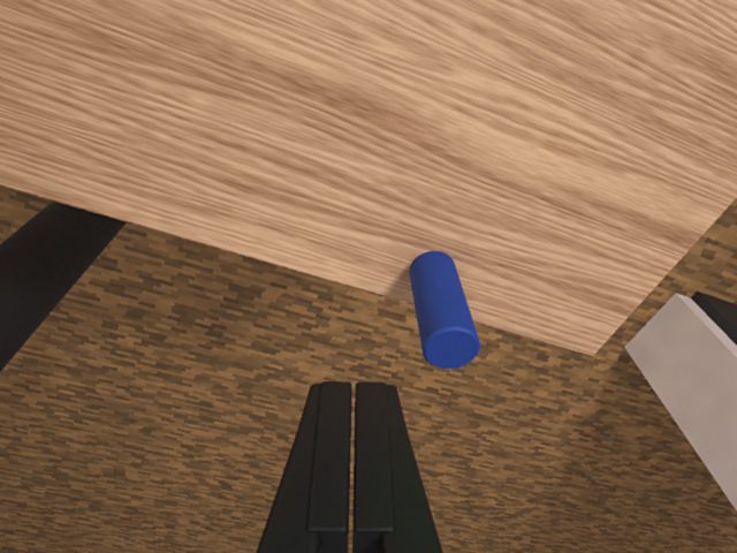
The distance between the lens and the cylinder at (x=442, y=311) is 17 cm.
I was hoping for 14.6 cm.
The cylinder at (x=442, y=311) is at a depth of 17 cm.
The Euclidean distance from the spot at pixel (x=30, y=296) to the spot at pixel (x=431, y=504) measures 181 cm.
